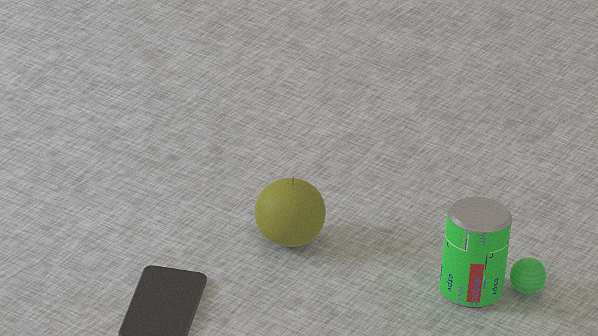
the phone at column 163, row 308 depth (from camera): 3.4 metres
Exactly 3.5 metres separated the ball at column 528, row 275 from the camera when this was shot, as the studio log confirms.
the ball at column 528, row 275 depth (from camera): 3.5 metres
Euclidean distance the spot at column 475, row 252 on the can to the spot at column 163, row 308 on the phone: 0.4 metres
